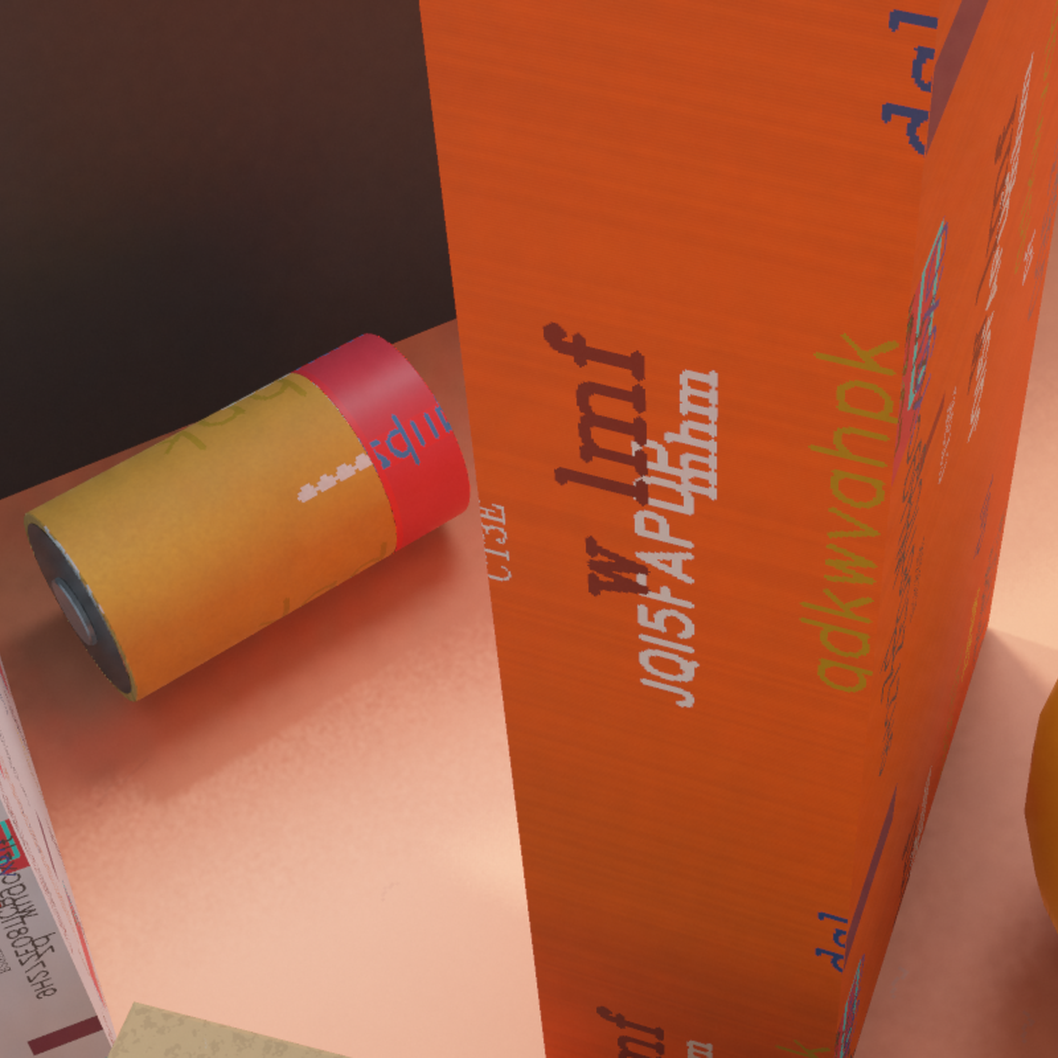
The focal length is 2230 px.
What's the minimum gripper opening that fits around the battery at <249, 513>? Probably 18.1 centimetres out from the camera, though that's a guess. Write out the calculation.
Distance from the camera ≈ 34.2 cm
Edge pixels: (204, 420), (302, 604)
Span in pixels = √((302 - 204)² + (604 - 420)²) = 208 px
Physical span = distance from the camera · span in pixels / focal length = 34.2 · 208 / 2230 = 3.2 cm
